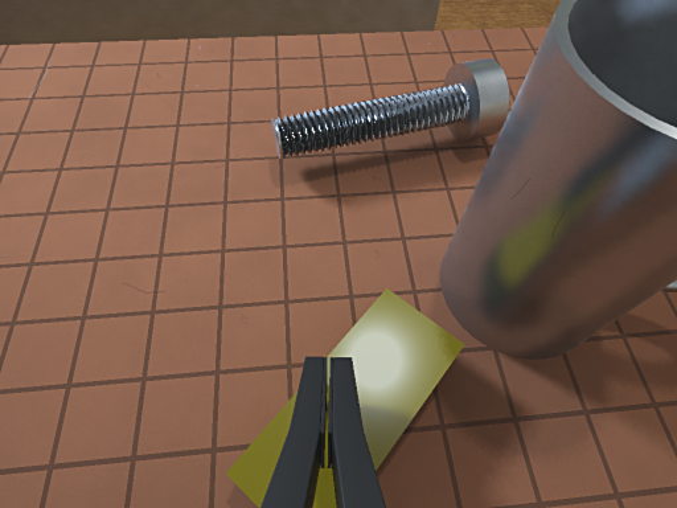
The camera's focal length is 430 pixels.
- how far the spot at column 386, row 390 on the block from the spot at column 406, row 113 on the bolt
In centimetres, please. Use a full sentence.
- From the spot at column 386, row 390 on the block to the spot at column 406, row 113 on the bolt it is 13.2 cm.
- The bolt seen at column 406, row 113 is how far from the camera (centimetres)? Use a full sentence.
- In camera coordinates, the bolt seen at column 406, row 113 has a depth of 20.7 cm.
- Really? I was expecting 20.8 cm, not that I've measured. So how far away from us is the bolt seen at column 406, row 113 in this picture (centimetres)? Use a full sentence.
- Seen from the camera, the bolt seen at column 406, row 113 lies at a depth of 20.7 cm.
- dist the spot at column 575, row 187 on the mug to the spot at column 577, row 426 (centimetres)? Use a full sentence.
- The segment joining the spot at column 575, row 187 on the mug and the spot at column 577, row 426 has a length of 10.4 cm.
